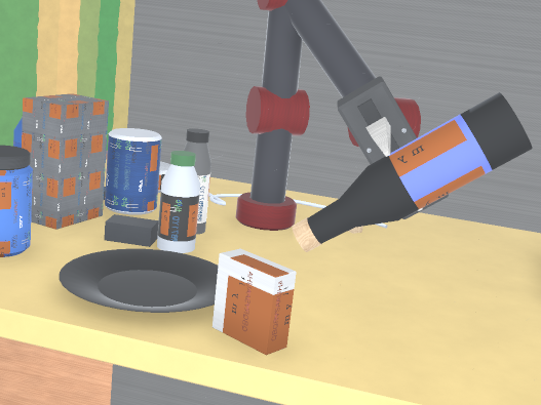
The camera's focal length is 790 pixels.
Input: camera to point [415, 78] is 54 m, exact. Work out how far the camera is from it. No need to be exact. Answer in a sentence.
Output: 54 m can't be right. It looks like about 54 inches.
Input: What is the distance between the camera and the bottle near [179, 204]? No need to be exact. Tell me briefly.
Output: Maybe 37 inches.
